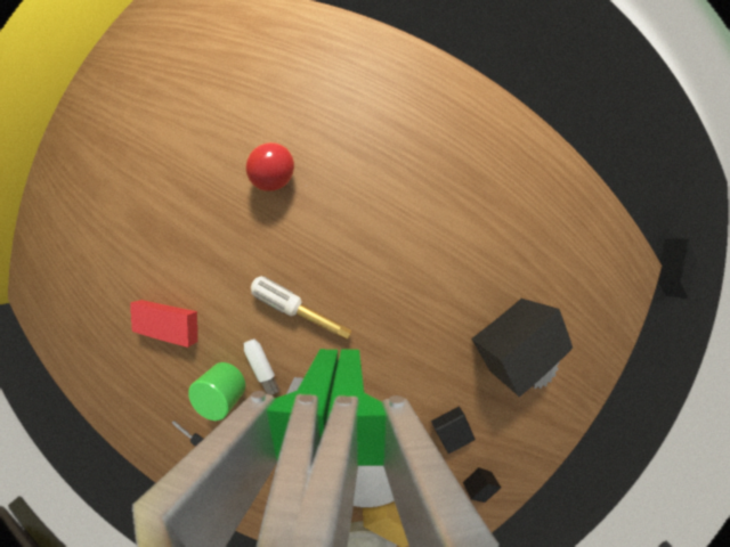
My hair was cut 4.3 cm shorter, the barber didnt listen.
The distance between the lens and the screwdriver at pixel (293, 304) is 21.2 cm.
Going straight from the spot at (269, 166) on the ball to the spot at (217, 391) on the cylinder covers 18.2 cm.
